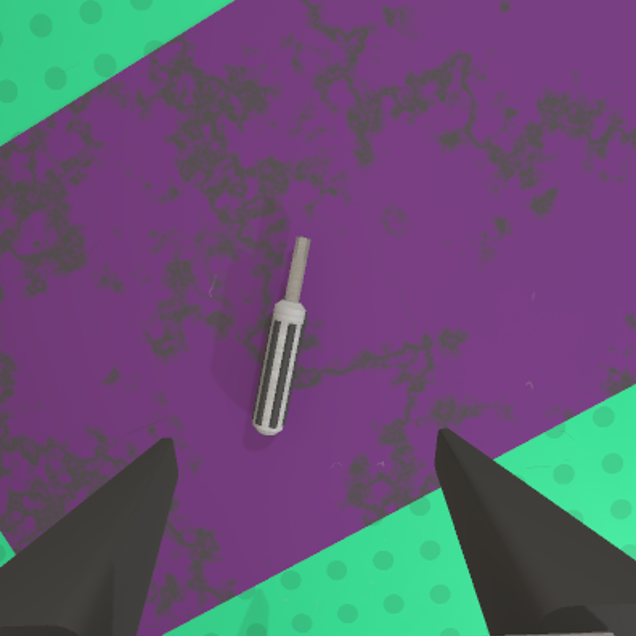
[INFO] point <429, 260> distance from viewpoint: 239 mm.
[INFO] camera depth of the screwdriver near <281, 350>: 227 mm.
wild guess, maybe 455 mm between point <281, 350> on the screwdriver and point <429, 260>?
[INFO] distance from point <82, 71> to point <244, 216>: 106 mm.
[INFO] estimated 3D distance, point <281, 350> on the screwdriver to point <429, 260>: 87 mm.
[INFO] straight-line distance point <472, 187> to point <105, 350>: 204 mm.
